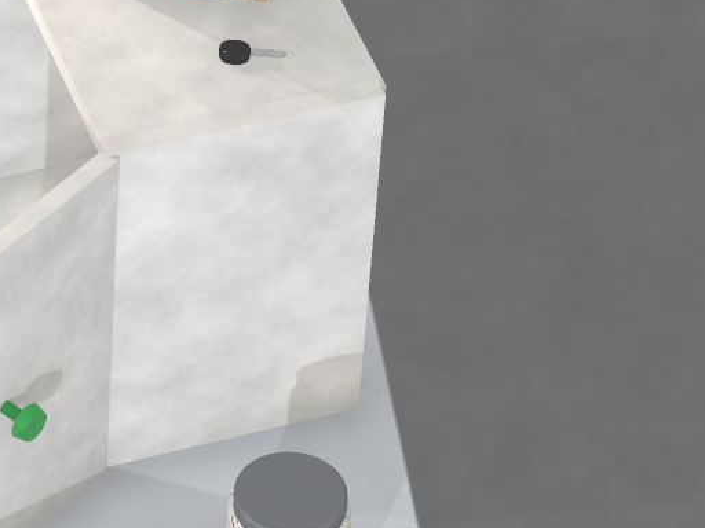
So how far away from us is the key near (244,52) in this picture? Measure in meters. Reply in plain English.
4.13 meters.

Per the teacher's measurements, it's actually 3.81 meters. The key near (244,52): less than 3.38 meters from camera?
no

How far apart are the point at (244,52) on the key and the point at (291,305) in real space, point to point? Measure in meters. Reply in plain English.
Straight line: 0.19 meters.

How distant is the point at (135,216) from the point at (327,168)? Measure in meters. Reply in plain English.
Straight line: 0.13 meters.

